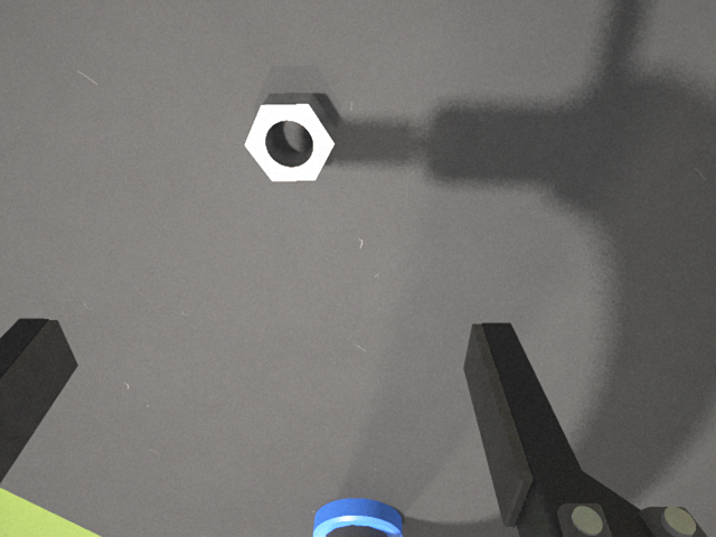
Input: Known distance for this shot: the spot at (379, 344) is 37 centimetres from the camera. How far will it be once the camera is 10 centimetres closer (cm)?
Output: 27 centimetres.
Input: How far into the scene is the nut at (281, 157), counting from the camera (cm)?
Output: ~26.9 centimetres.
